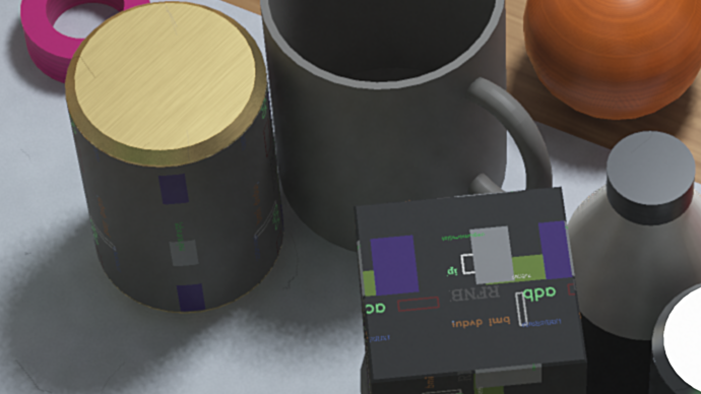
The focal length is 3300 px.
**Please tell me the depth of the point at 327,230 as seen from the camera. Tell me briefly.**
Around 1.286m.

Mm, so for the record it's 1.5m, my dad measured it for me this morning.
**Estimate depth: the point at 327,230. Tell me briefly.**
Depth: 1.5m.

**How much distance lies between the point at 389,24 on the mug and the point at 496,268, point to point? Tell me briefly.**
Straight line: 0.337m.

